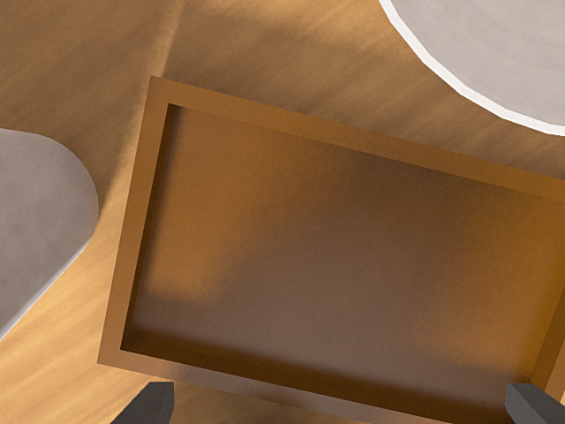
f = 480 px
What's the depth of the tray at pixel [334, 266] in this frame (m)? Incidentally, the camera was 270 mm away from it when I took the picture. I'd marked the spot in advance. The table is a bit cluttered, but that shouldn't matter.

0.27m.

